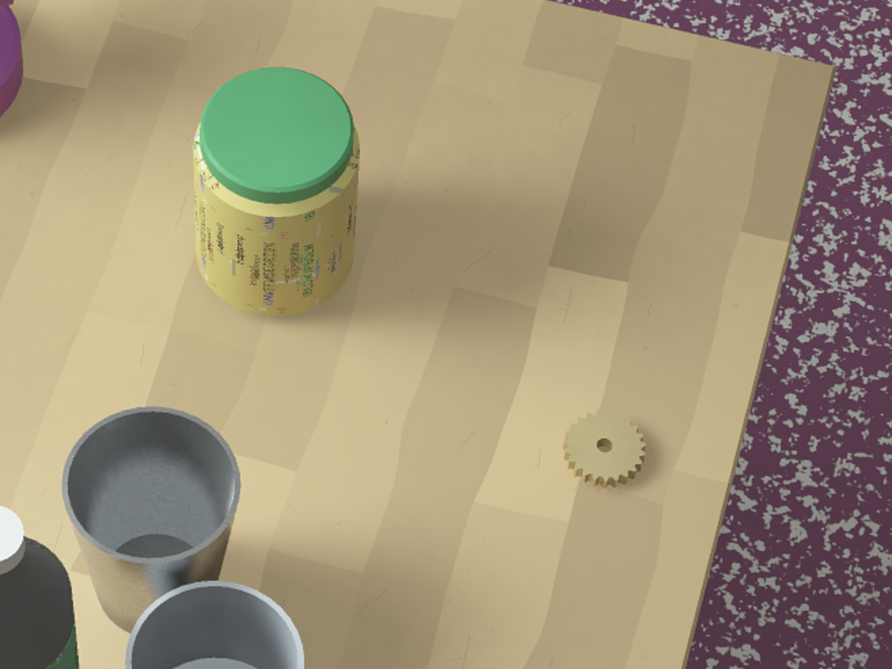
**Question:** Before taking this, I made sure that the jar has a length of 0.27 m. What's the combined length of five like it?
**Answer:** 1.35 m

